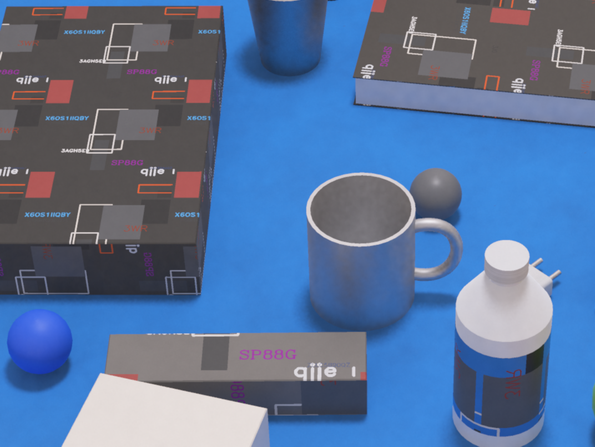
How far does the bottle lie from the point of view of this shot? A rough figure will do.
128 cm.
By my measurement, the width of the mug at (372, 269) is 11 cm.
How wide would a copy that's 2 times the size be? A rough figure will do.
It works out to 22 cm.
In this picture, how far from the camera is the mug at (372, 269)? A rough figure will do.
The camera is 134 cm from the mug at (372, 269).
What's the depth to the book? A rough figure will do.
The camera is 158 cm from the book.
